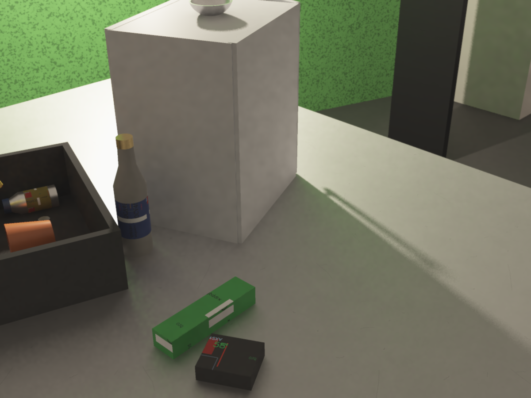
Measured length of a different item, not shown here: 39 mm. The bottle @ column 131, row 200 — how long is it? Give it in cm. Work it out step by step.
Depth: about 118.9 cm
Opposite edges: (123, 133), (138, 256)
Size in pixels = sqrt((138 - 123)^2 + (256 - 133)^2) = 124 px
Focal length: about 660 px
Real size = depth * size in pixels / focal length = 118.9 * 124 / 660 = 22.3 cm
